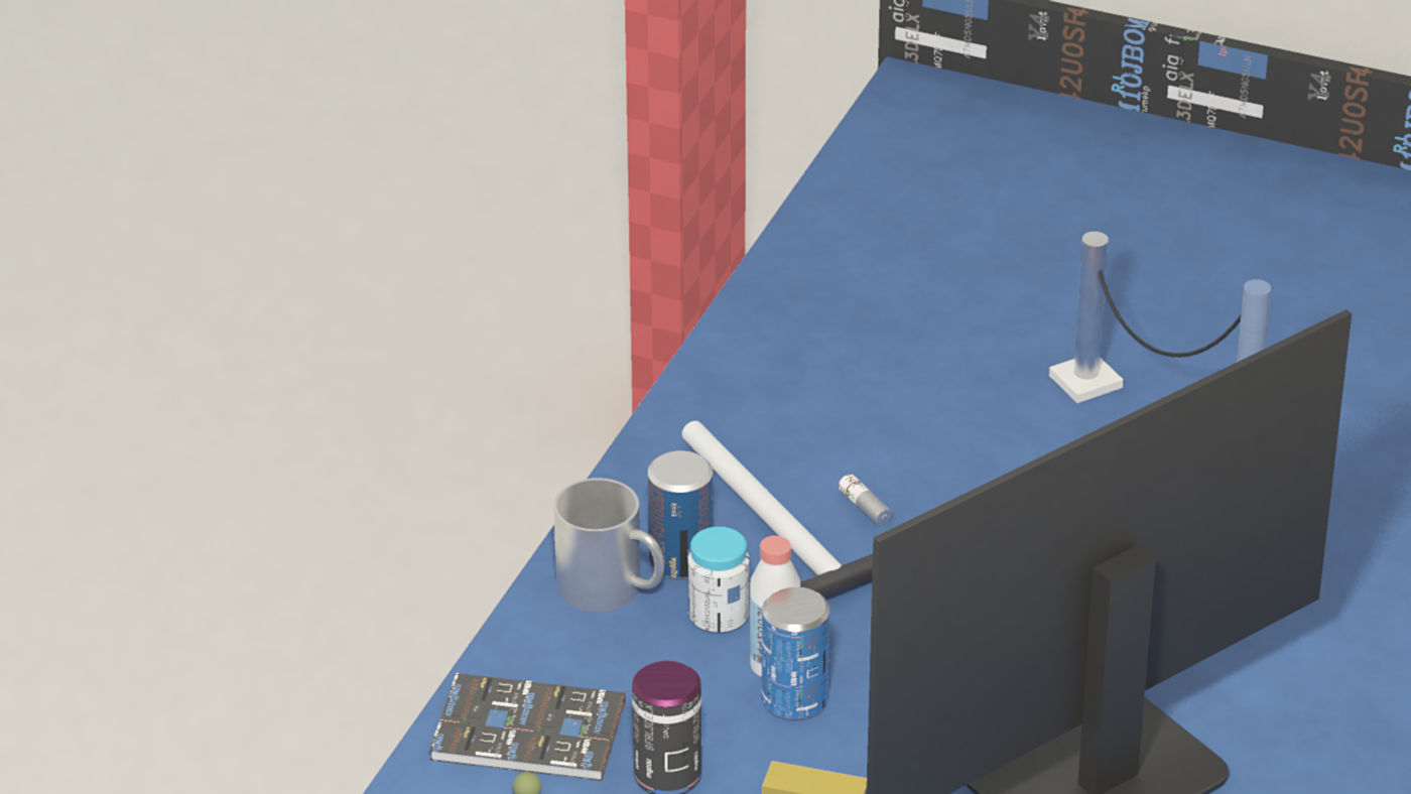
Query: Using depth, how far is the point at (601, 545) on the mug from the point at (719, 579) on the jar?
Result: 0.13 meters
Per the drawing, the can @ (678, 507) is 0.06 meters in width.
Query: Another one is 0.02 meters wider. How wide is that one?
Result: 0.08 meters
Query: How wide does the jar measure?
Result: 0.06 meters
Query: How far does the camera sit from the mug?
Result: 3.76 meters
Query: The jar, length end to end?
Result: 0.1 meters
